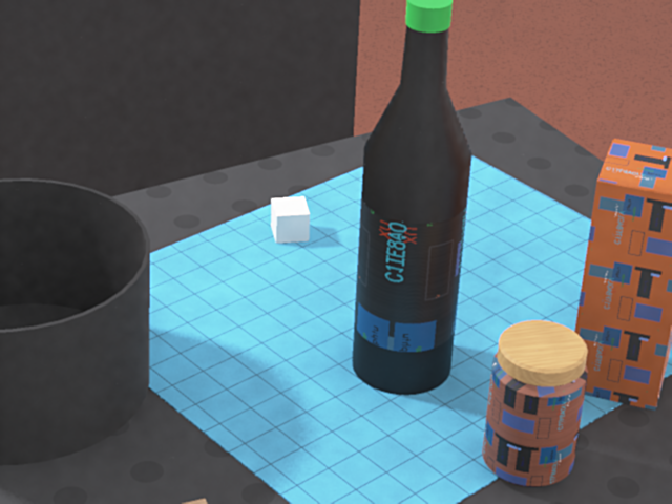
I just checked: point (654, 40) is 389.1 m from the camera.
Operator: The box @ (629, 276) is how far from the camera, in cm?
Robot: 110.6 cm
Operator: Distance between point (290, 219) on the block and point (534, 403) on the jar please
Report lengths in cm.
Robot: 35.8 cm
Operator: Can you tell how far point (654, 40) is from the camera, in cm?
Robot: It looks closer to 389.1 cm, so I'd double-check that 389.1 m.
